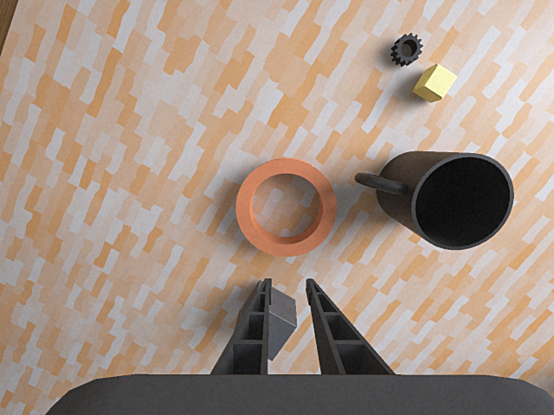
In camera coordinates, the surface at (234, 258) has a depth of 31.6 centimeters.
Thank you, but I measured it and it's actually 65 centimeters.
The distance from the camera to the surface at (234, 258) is 65 centimeters.
